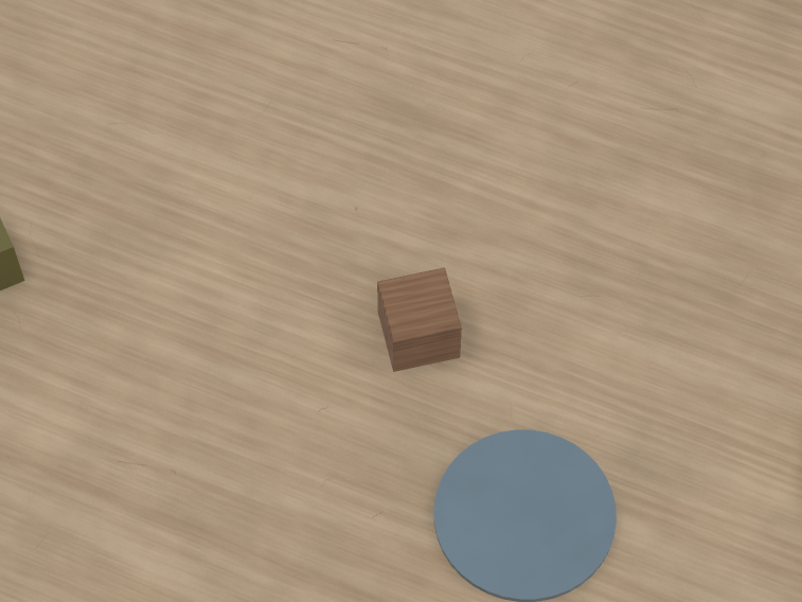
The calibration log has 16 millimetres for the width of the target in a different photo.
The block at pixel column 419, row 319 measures 37 millimetres across.
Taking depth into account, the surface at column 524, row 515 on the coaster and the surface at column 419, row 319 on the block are 108 millimetres apart.
